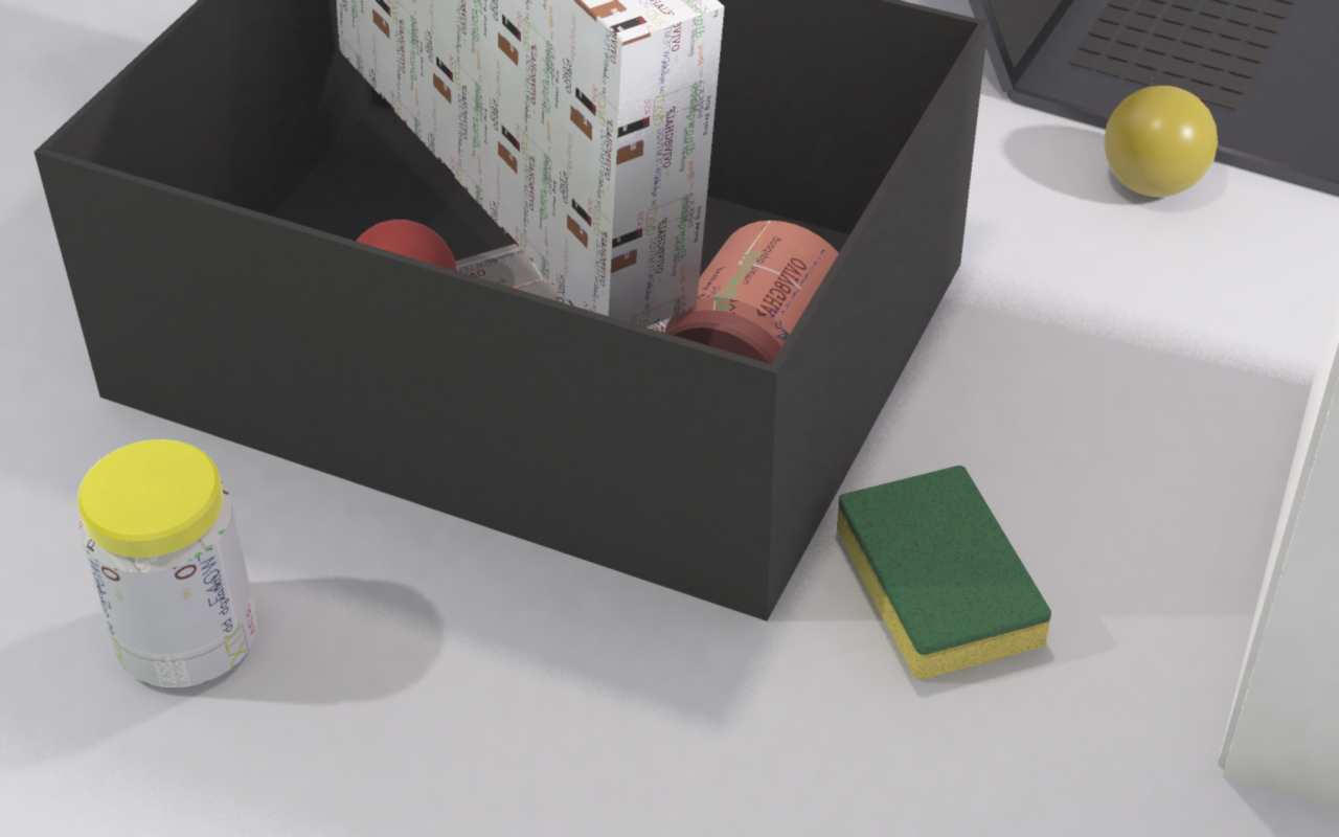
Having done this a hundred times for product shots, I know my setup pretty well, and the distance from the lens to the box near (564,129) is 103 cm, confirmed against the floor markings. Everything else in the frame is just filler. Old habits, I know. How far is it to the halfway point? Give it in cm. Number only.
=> 51.5
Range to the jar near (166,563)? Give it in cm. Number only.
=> 97.2
